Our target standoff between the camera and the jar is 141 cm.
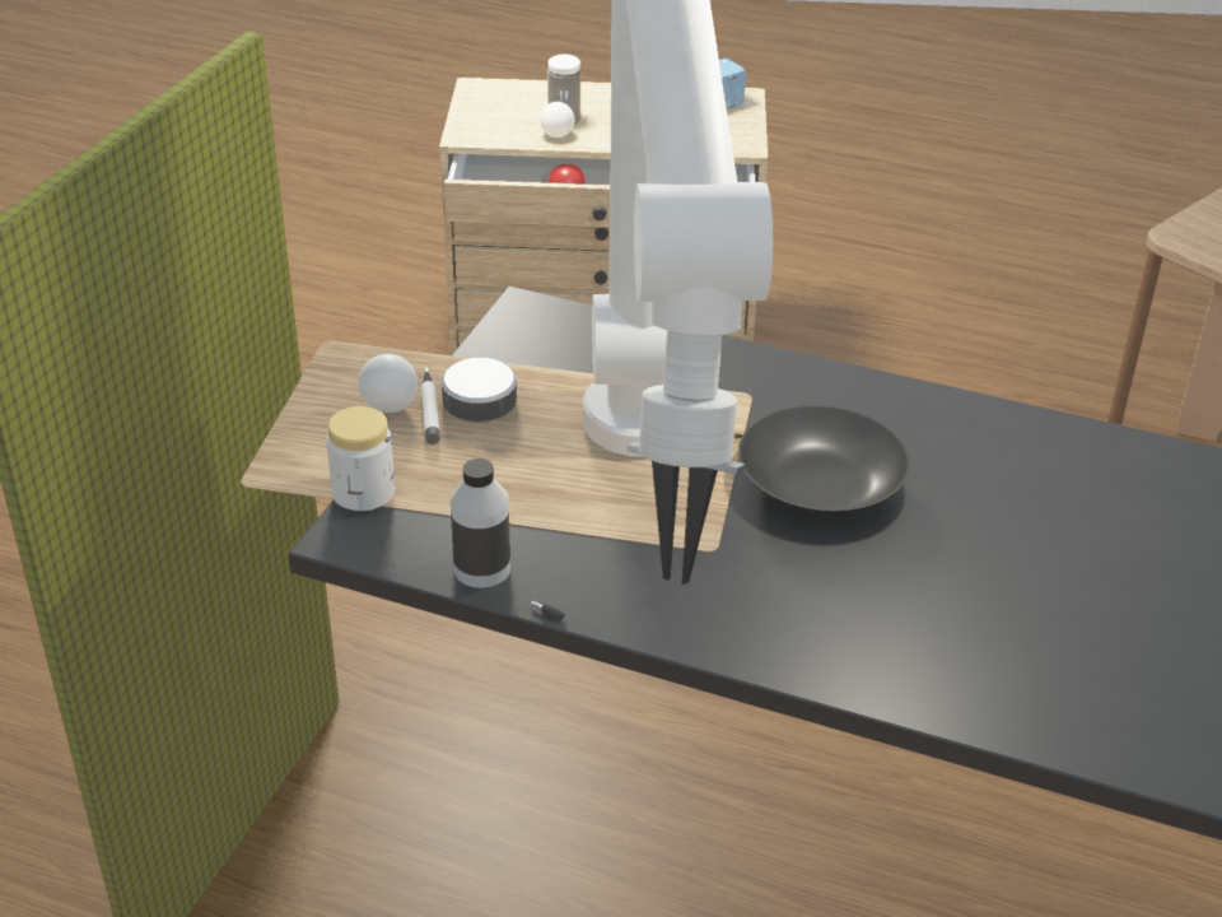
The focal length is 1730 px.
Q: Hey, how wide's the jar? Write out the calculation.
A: Distance from the camera ~ 178.3 cm
Edge pixels: (328, 462), (391, 455)
Span in the image = sqrt((391 - 328)**2 + (462 - 455)**2) = 63 px
Real span = distance from the camera * span in the image / focal length = 178.3 * 63 / 1730 = 6.5 cm
